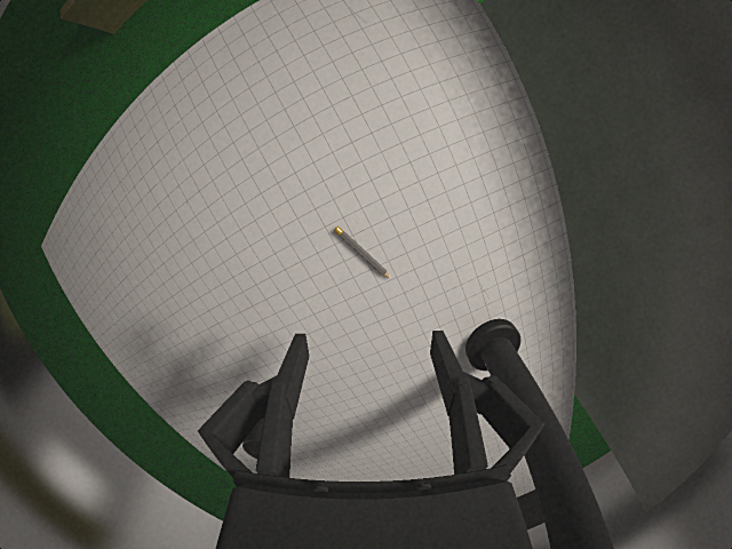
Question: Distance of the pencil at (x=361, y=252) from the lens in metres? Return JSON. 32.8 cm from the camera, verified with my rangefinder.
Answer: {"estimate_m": 0.328}

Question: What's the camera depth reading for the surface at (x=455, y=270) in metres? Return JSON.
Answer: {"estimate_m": 0.346}

